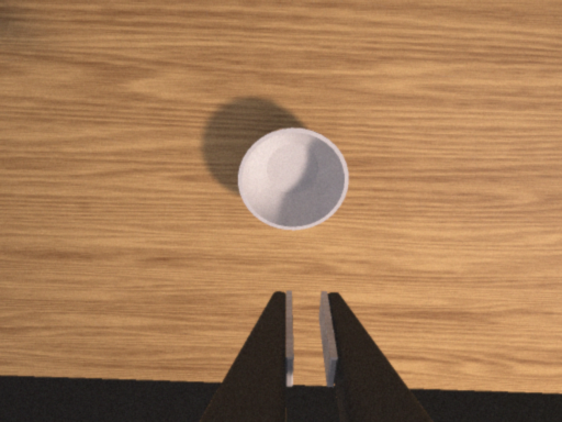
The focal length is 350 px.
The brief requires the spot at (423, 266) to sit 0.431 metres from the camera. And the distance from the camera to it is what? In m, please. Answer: 0.337 metres.
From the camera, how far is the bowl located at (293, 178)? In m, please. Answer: 0.29 metres.
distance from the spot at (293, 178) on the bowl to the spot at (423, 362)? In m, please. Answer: 0.279 metres.
